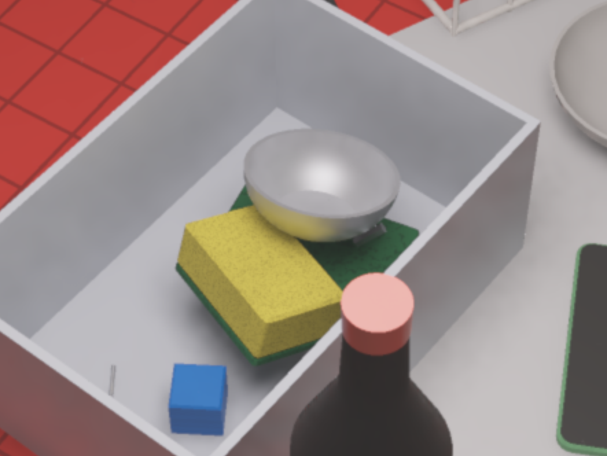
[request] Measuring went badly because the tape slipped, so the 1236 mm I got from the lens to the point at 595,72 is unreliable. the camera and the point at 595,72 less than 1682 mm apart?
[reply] Yes.
